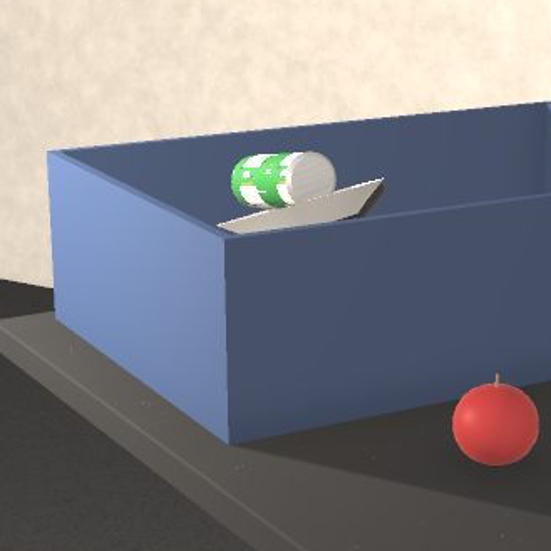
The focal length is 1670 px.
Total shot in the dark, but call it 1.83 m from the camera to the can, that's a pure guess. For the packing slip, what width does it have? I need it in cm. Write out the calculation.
Depth ≈ 157.1 cm
Opposite edges: (282, 155), (285, 207)
Size in pixels = sqrt((285 - 282)^2 + (207 - 155)^2) = 52 px
Physical size = depth * size in pixels / focal length = 157.1 * 52 / 1670 = 4.9 cm
